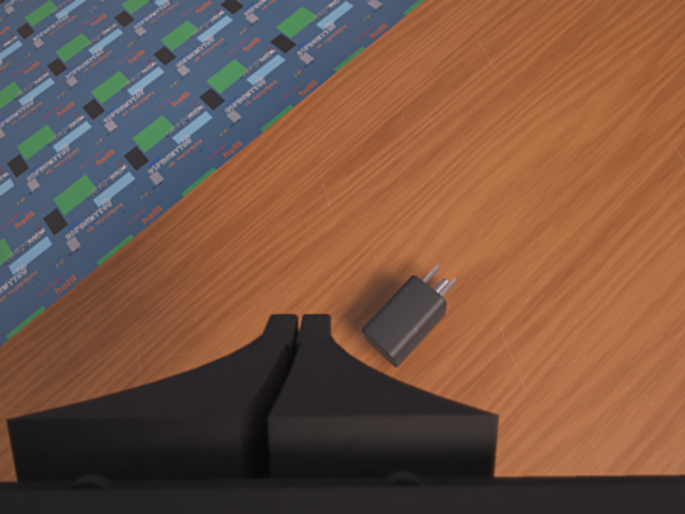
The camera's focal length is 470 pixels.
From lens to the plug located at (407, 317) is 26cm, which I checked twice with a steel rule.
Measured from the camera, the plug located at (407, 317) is 26cm away.
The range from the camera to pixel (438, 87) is 36.1cm.
